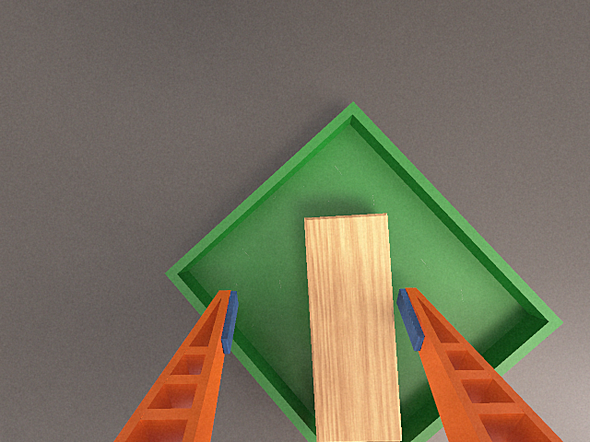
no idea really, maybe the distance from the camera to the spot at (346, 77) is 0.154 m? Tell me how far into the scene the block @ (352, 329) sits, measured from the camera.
0.124 m
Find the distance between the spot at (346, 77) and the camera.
0.148 m
